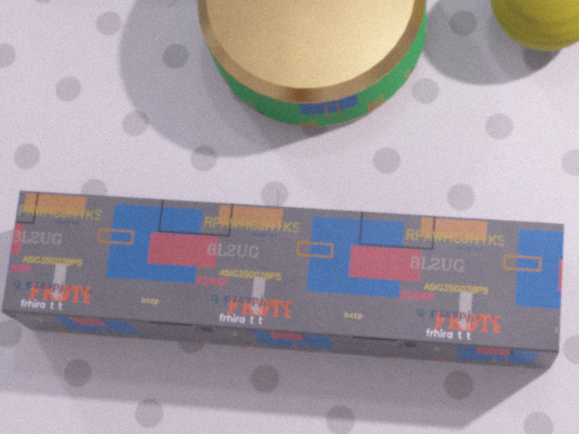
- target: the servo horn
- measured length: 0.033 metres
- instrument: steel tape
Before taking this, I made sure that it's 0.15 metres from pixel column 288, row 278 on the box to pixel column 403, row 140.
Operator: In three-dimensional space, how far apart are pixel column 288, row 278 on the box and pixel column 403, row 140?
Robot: 0.15 metres
